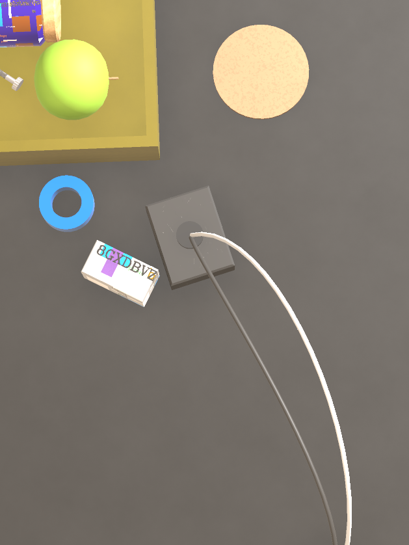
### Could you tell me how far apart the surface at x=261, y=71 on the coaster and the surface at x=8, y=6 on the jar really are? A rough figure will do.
0.3 meters

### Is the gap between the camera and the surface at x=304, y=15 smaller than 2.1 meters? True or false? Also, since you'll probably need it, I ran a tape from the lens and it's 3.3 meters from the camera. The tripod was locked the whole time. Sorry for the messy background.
false

